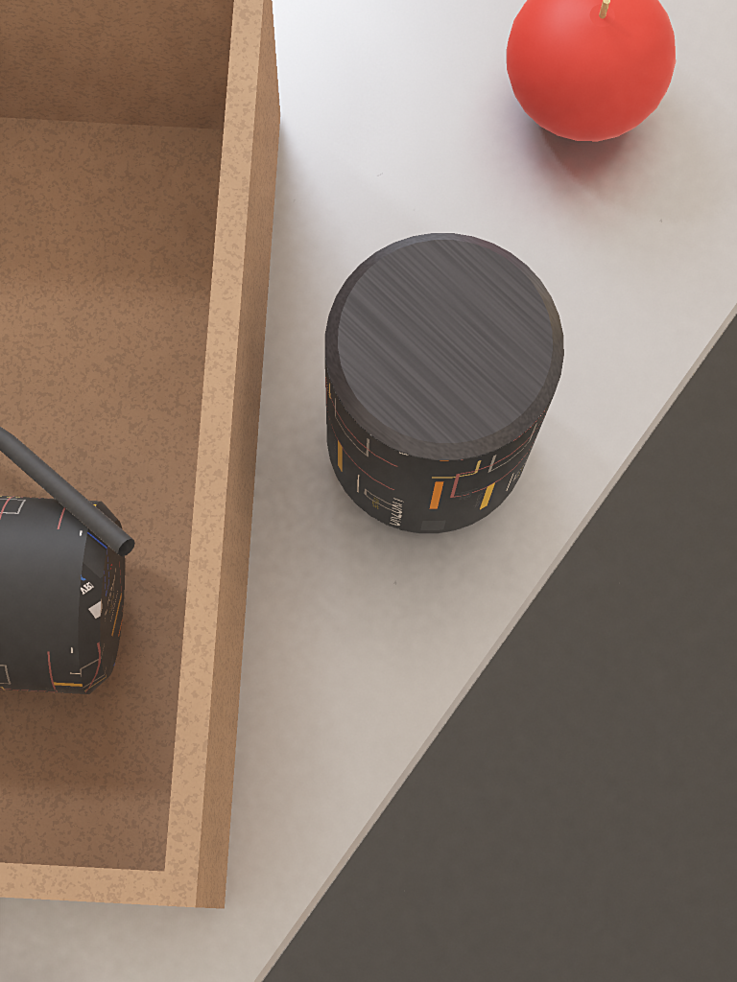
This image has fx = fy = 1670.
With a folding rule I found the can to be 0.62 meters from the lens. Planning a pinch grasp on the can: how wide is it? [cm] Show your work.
Depth: about 62.0 cm (your figure)
Opposite edges: (325, 383), (558, 383)
Size in pixels = 558 - 325 = 233 px
Real size = depth * size in pixels / focal length = 62.0 * 233 / 1670 = 8.7 cm
